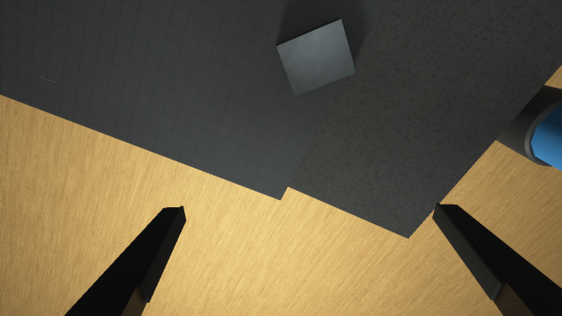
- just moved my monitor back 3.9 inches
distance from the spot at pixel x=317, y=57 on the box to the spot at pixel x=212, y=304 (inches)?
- About 69.4 inches.
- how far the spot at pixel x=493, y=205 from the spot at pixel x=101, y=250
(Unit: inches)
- About 78.8 inches.
